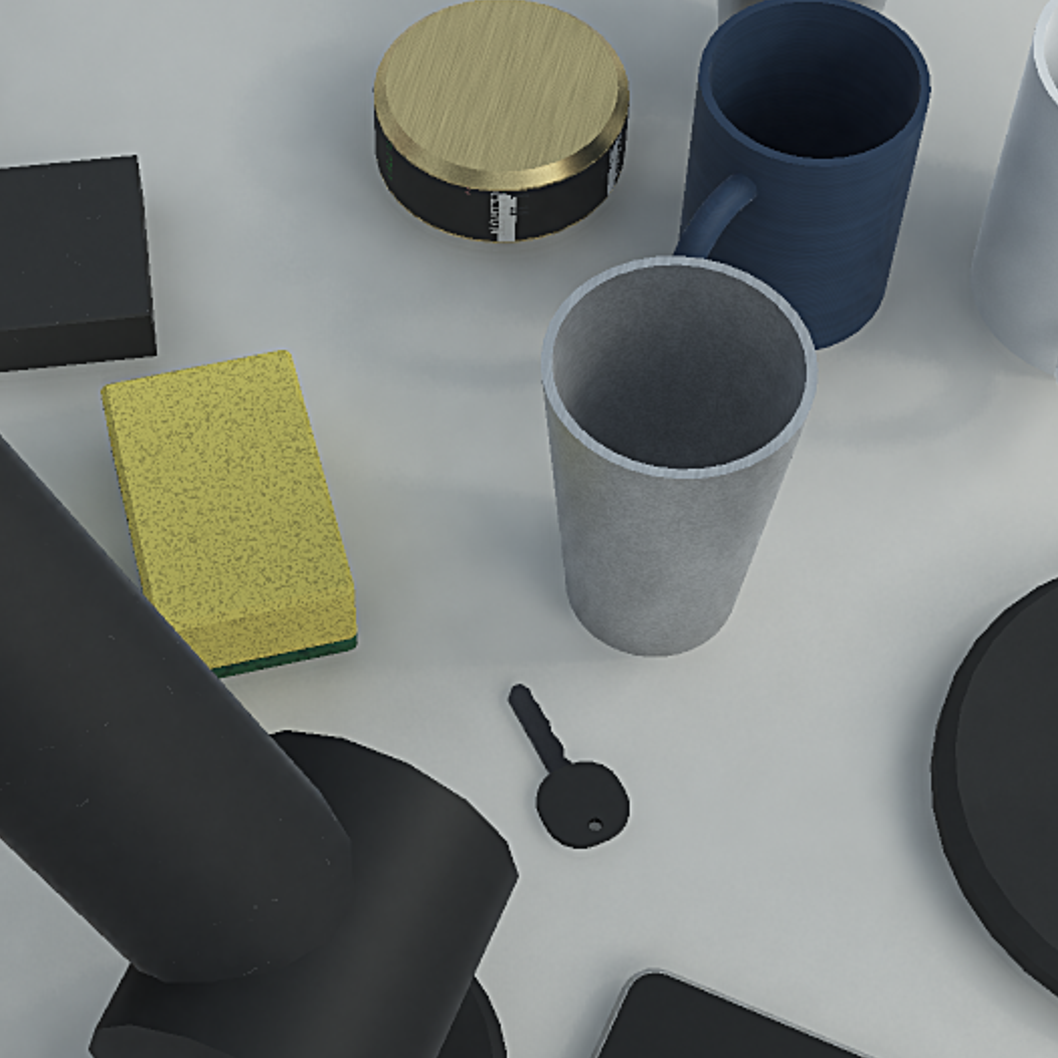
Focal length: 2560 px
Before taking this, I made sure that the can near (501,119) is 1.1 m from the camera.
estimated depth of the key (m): 0.976
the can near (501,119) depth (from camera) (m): 1.1
